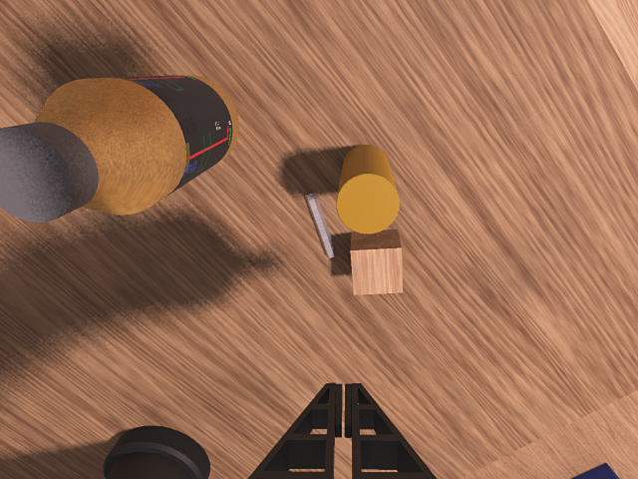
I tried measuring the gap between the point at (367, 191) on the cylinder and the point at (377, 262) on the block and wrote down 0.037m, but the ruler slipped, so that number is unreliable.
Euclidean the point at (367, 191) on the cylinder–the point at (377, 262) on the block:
0.076m.
